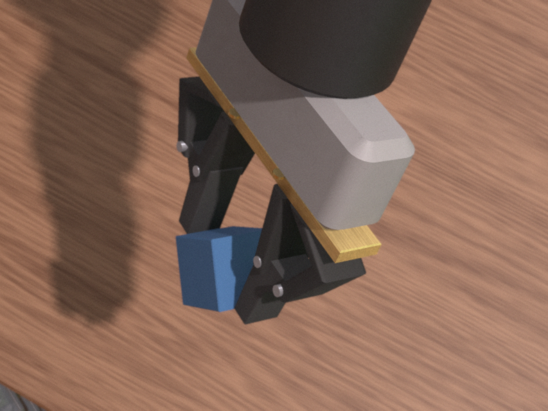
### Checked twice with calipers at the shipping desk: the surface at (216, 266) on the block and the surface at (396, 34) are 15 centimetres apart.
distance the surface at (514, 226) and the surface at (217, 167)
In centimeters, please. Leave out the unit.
37.4

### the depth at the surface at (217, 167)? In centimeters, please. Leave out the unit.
51.3

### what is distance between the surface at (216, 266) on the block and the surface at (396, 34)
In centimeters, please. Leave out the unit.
15

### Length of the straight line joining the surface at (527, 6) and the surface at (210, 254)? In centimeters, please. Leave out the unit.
46.3

